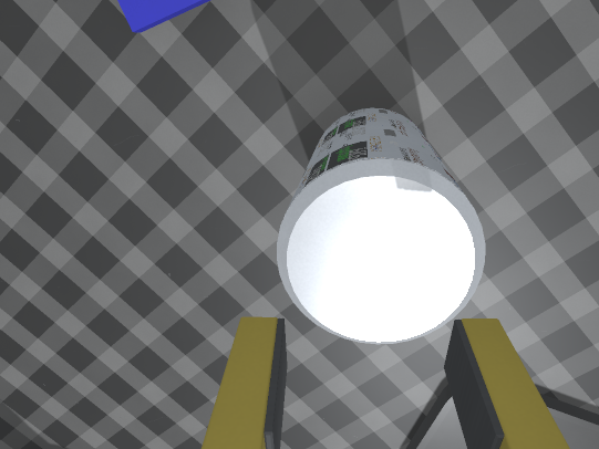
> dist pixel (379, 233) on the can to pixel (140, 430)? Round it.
32 centimeters
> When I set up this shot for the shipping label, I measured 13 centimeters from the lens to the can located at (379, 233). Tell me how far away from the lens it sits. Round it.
13 centimeters
